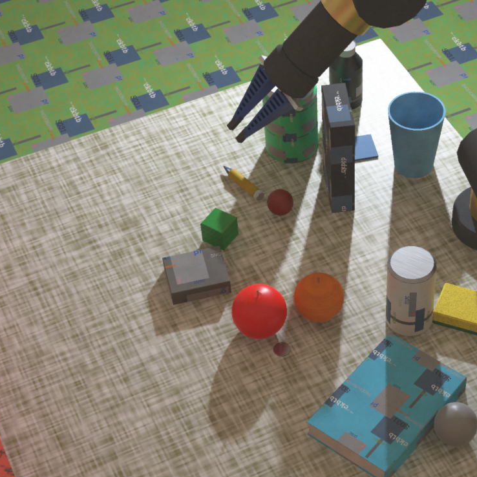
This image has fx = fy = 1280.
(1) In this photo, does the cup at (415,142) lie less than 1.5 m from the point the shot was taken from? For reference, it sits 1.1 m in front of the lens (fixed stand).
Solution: Yes.
